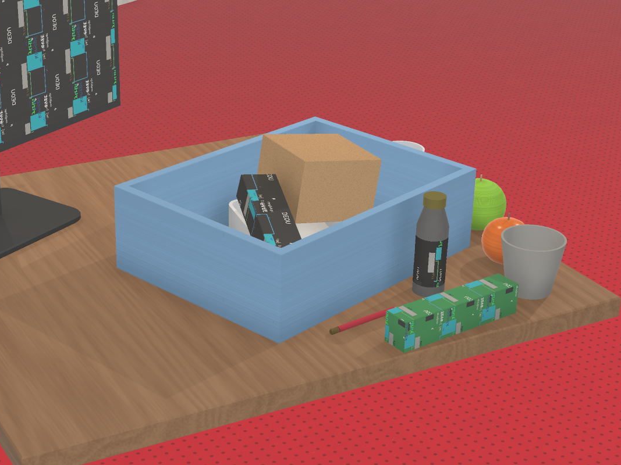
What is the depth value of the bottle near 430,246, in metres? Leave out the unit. 1.72
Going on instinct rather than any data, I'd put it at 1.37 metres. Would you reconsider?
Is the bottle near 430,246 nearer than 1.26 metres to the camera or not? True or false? false
